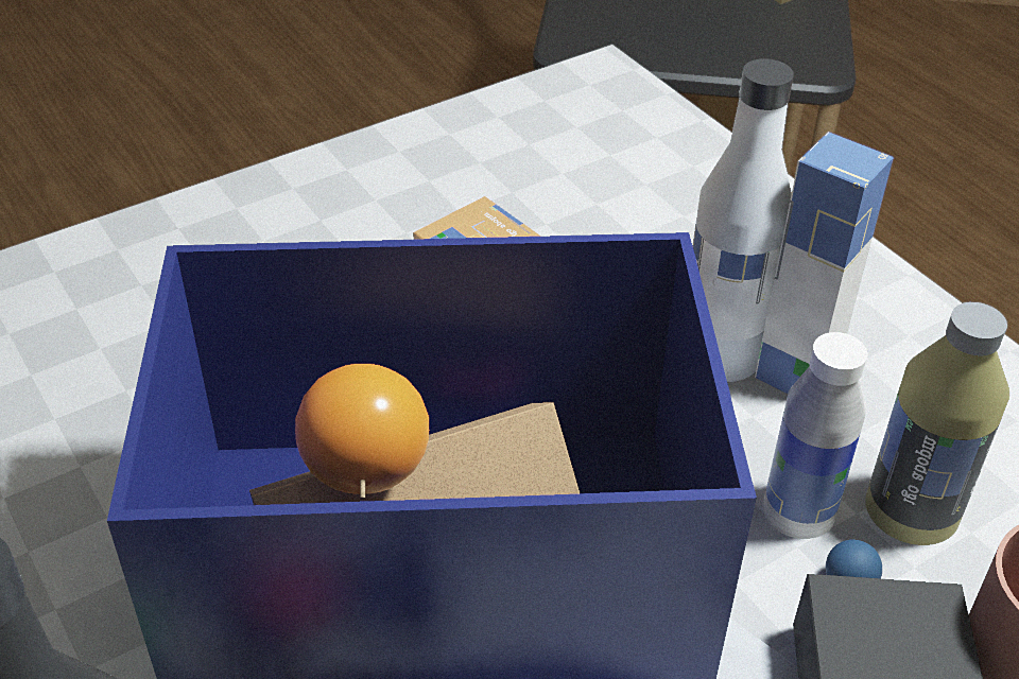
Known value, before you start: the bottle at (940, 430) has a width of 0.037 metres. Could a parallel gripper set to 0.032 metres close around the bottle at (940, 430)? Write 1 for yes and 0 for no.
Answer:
0
